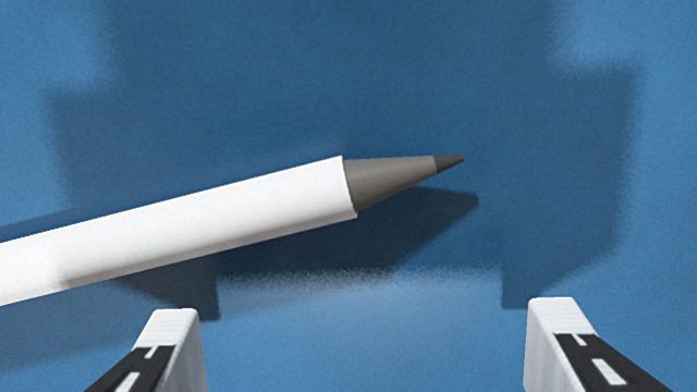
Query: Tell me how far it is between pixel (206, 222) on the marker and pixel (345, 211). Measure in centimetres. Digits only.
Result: 2.7
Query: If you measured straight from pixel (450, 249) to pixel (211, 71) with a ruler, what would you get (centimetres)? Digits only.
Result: 6.2
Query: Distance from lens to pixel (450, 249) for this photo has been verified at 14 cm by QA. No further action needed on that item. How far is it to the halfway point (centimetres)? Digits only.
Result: 7
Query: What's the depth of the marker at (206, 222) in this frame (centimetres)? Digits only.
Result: 12.3
